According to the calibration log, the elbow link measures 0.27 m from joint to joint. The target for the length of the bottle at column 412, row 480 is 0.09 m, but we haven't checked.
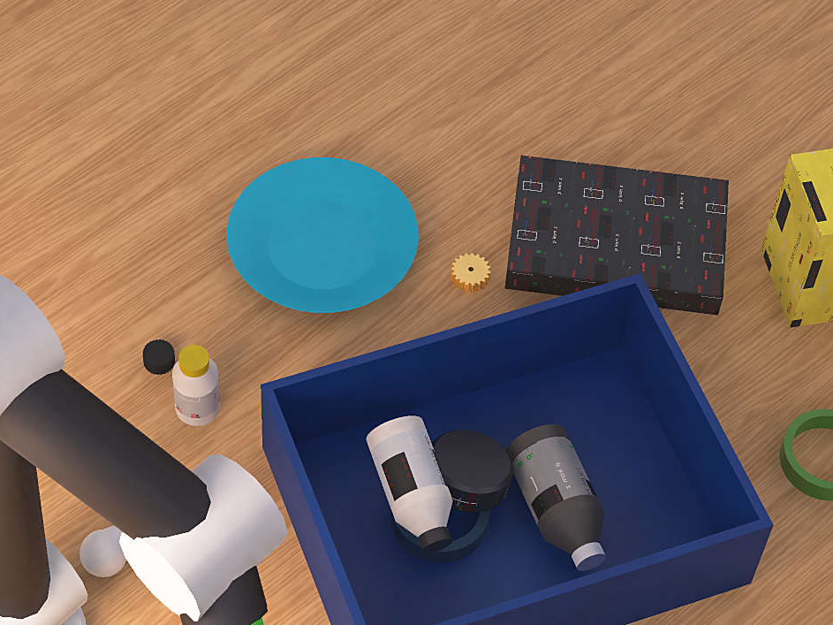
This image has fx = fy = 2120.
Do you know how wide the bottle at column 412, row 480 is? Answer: 0.06 m
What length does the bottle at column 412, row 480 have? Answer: 0.13 m
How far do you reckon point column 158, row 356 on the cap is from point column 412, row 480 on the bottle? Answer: 0.33 m
